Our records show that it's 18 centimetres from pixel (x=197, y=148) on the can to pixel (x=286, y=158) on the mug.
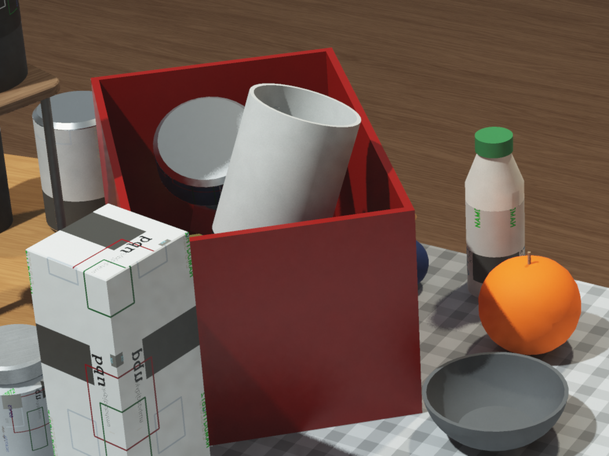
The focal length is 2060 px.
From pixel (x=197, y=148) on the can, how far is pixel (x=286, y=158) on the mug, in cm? According to the information above, 18 centimetres.
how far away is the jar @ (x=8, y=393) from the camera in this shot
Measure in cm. Depth: 170 centimetres.
